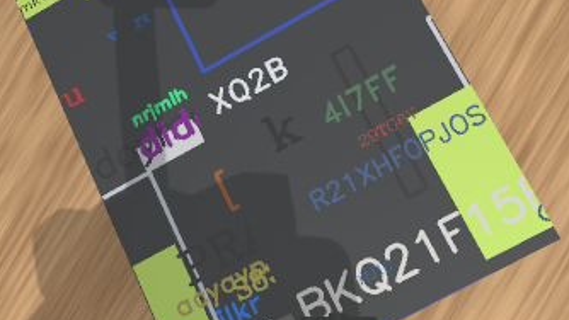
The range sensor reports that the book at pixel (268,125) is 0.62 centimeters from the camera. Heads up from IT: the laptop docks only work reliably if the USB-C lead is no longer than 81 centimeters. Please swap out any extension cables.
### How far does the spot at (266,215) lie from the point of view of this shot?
Roughly 21 centimeters from the viewpoint.

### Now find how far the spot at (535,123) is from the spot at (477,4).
That's roughly 5.1 centimeters.

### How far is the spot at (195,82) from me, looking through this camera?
The depth is 22.8 centimeters.

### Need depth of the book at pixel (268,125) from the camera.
It looks closer to 21.7 centimeters, so I'd double-check that 0.62 centimeters.

